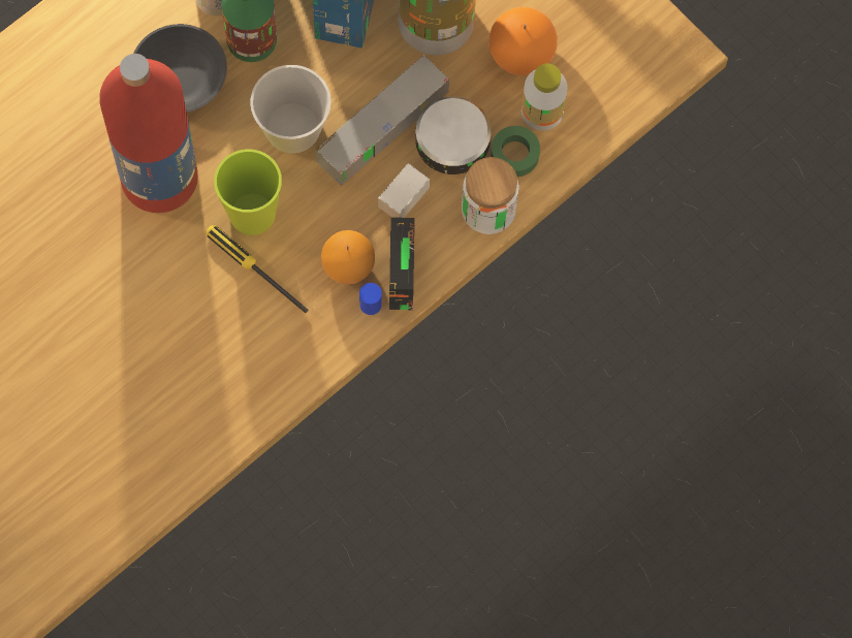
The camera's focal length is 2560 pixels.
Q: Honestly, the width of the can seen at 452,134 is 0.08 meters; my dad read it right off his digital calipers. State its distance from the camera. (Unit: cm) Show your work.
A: Real span ≈ 8.0 cm (your figure)
Edge pixels: (415, 135), (490, 135)
Apparent span = 490 - 415 = 75 px
Distance from the camera = focal length * real span / apparent span = 2560 * 8.0 / 75 = 273.1 cm
